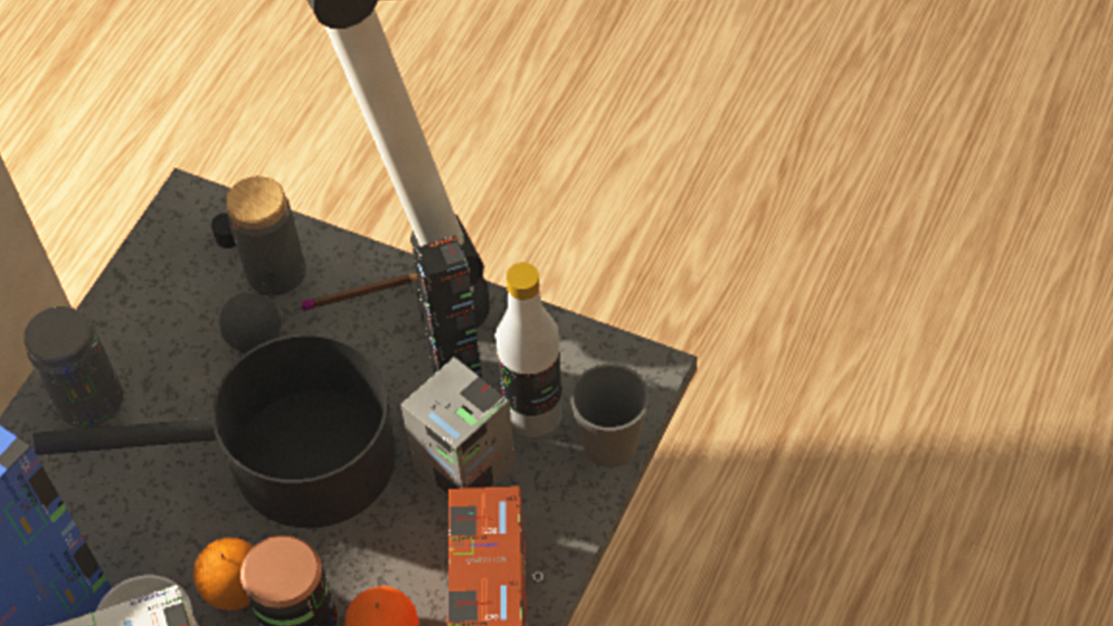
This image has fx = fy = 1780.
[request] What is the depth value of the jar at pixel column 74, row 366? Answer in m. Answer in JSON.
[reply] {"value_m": 1.73}
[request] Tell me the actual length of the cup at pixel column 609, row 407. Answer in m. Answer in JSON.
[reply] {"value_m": 0.1}
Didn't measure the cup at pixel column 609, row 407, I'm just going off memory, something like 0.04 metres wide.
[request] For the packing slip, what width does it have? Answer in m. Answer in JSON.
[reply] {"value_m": 0.07}
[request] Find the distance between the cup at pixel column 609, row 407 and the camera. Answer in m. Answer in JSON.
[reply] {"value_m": 1.79}
